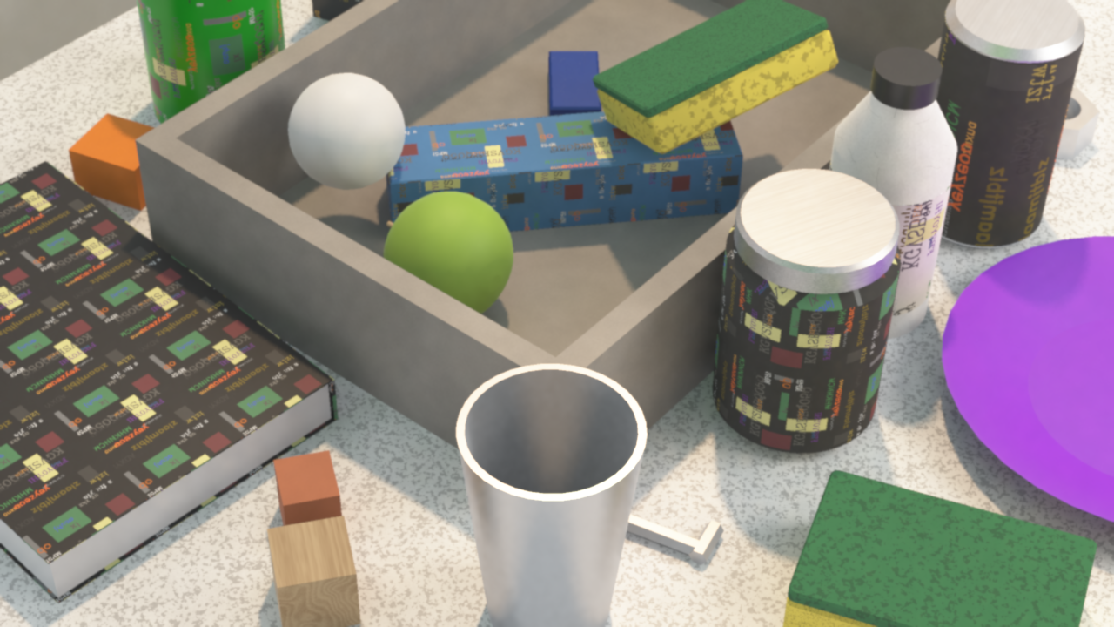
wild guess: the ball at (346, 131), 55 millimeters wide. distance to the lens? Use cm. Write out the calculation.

True span ≈ 5.5 cm
Edges: (305, 171), (387, 90)
Span in the image = √((387 − 305)² + (171 − 90)²) = 115 px
Focal length ≈ 1930 px
Depth = focal length × true span ÷ span in the image = 1930 × 5.5 ÷ 115 = 92.3 cm
